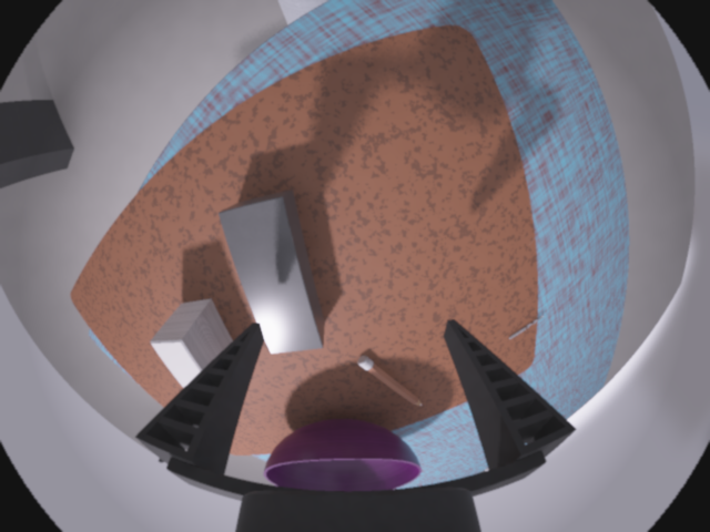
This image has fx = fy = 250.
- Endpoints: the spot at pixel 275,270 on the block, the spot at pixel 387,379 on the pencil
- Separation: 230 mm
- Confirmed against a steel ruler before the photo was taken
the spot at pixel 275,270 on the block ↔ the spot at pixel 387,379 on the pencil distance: 230 mm
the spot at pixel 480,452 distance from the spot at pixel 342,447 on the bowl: 667 mm
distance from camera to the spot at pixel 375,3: 146 mm
